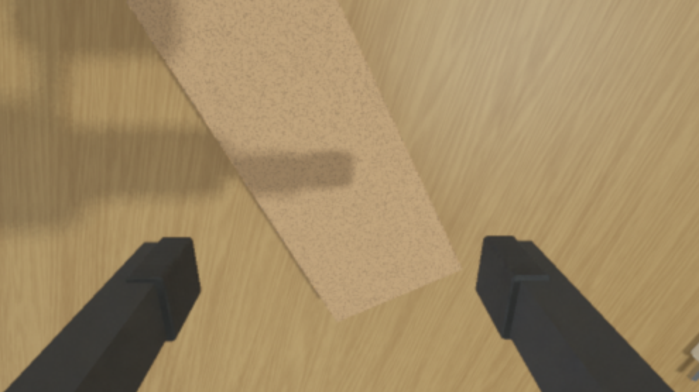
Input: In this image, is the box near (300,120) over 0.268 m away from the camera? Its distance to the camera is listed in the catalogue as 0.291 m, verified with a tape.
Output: Yes.
